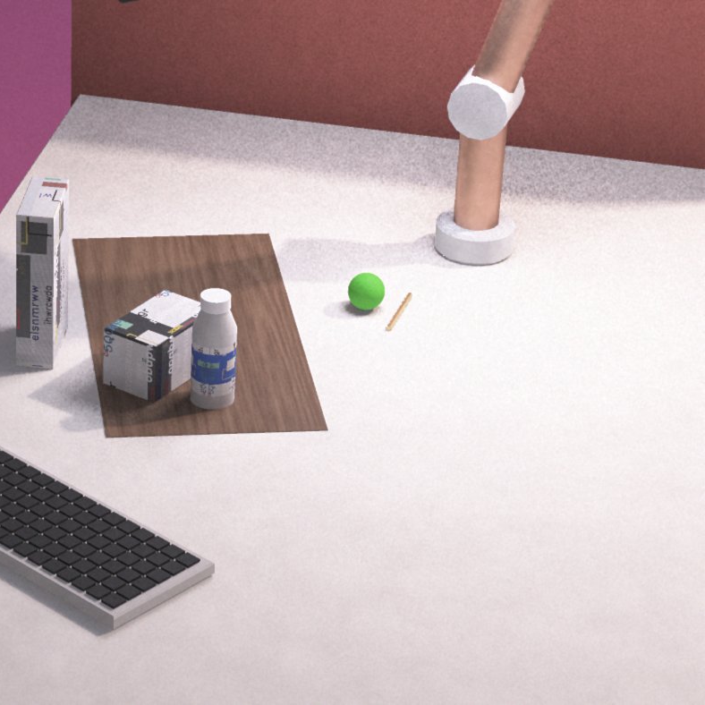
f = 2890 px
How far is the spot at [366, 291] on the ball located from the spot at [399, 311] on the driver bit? approx. 0.04 m
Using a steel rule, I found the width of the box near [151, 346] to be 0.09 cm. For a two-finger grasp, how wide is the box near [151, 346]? 0.09 cm can't be right. It looks like about 0.09 m.
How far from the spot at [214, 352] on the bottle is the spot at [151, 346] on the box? approx. 0.06 m
